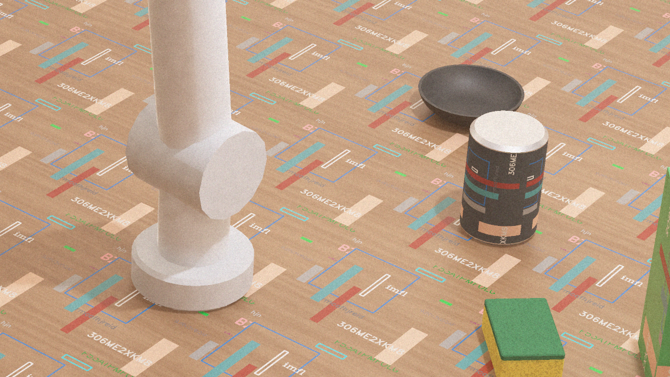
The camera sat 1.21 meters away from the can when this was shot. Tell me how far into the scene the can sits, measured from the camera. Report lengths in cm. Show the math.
Depth = 121.0 cm (as stated)
No estimate is needed, so the answer is 121.0 cm.
